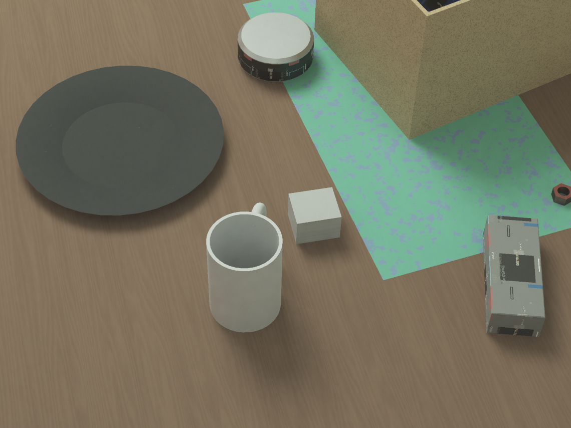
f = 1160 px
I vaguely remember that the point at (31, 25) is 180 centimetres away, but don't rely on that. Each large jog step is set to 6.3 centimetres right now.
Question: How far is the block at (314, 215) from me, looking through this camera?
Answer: 112 centimetres.

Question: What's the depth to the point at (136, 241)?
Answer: 113.5 centimetres.

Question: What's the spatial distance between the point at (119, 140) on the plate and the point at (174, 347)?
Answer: 26.6 centimetres.

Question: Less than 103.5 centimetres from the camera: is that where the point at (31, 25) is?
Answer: No.

